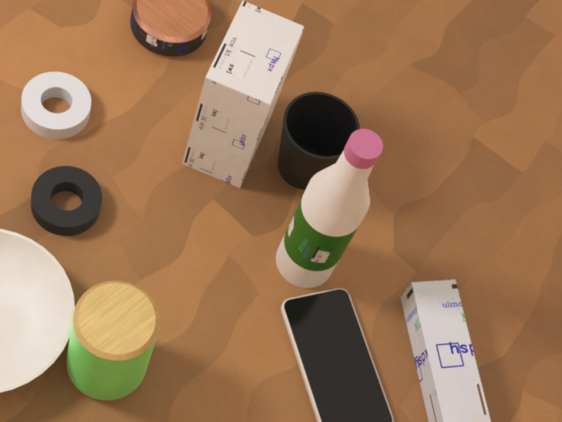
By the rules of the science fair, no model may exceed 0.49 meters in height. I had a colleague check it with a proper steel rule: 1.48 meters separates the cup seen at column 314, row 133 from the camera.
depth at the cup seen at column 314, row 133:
1.48 meters
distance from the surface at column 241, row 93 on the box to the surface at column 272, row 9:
0.34 meters
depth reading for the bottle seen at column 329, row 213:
1.26 meters
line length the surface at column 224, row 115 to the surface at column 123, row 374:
0.32 meters
